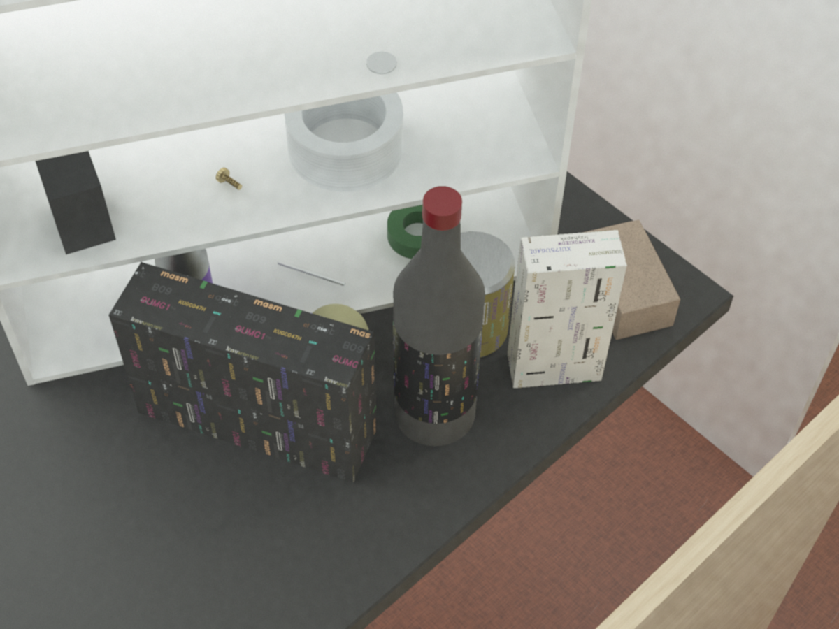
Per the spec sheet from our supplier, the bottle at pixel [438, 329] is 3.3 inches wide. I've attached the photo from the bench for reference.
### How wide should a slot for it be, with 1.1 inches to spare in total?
4.4 inches.

